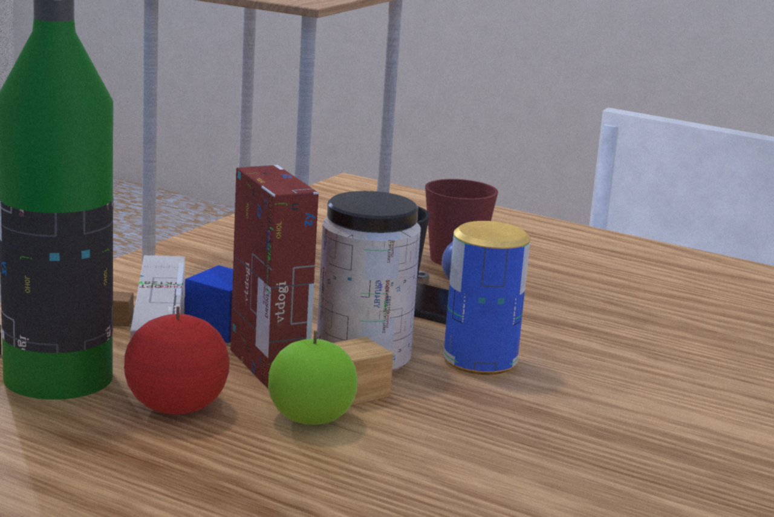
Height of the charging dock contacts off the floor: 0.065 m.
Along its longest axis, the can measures 0.132 m.
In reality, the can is 0.064 m wide.
